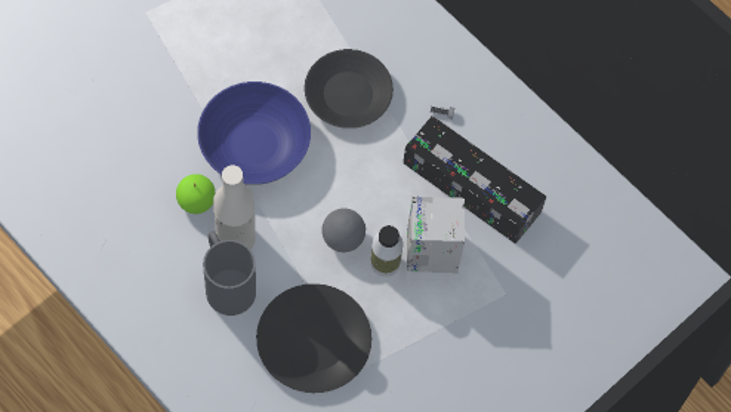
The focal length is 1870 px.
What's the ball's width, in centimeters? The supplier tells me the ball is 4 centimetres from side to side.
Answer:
4 centimetres
